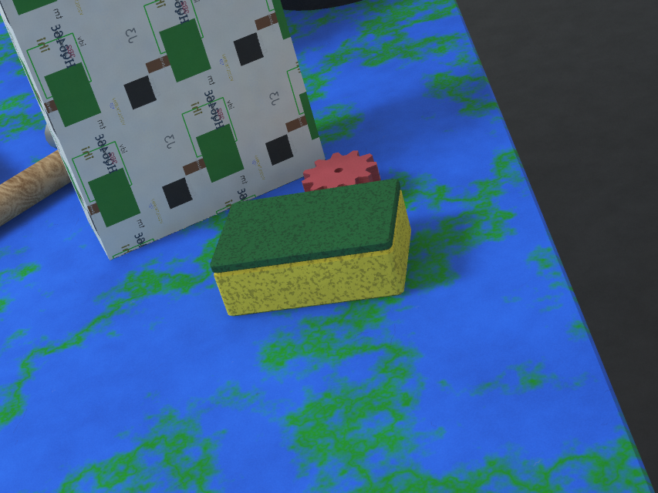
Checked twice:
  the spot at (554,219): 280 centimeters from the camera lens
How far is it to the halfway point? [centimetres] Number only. 140
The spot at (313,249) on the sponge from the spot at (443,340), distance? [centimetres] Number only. 12.1
